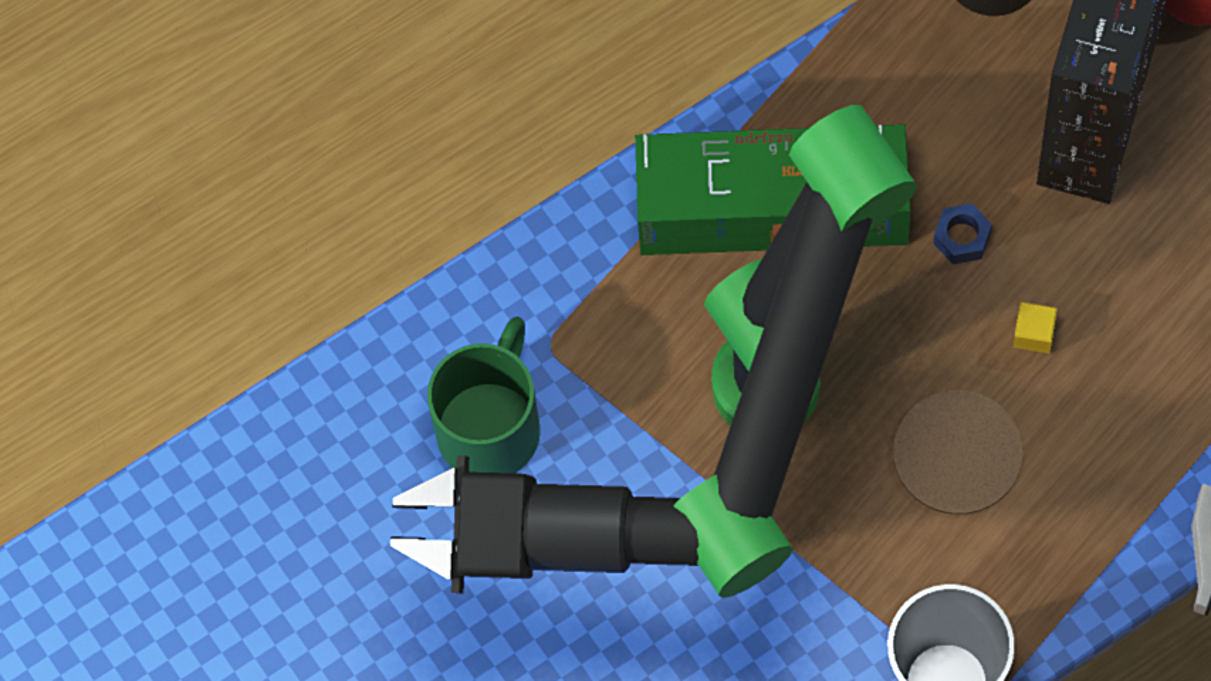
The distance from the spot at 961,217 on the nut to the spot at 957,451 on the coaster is 18 cm.
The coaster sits 338 cm from the camera.
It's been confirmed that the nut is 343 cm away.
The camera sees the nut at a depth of 343 cm.
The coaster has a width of 9 cm.
